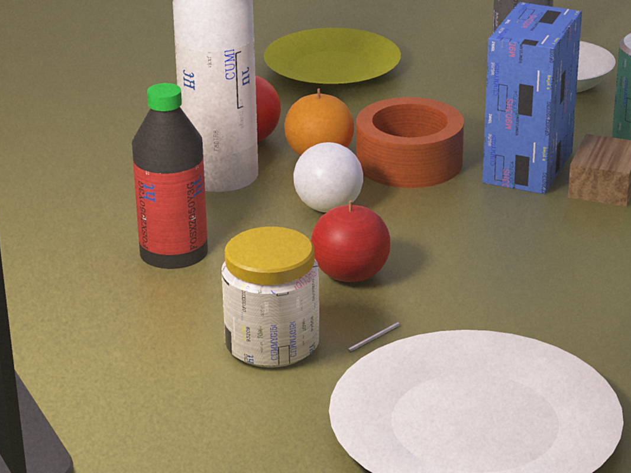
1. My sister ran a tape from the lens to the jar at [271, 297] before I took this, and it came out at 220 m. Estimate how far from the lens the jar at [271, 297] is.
About 1.41 m, going by the photo. Is 220 m a typo?
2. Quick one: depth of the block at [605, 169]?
1.67 m
